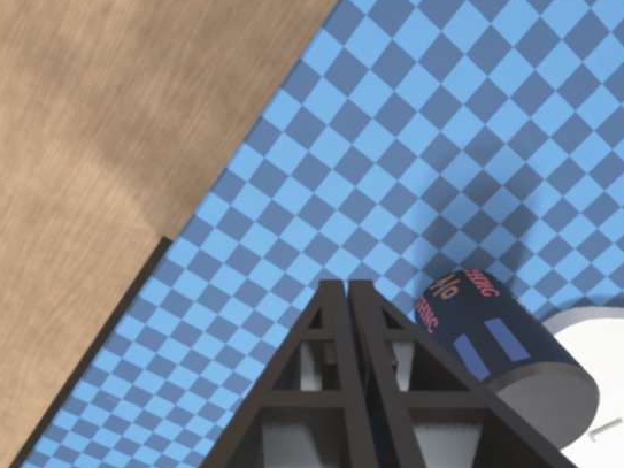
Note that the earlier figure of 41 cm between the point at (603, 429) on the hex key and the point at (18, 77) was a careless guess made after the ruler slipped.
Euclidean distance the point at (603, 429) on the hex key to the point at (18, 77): 124.8 cm
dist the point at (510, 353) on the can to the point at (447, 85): 16.2 cm
